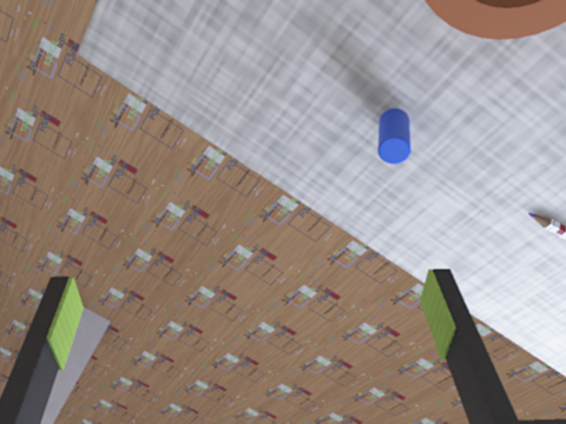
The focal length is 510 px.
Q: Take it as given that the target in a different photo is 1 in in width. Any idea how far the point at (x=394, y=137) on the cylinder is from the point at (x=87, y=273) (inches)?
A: 58.7
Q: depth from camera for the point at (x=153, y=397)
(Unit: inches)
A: 79.3
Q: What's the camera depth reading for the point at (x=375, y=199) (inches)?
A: 16.9
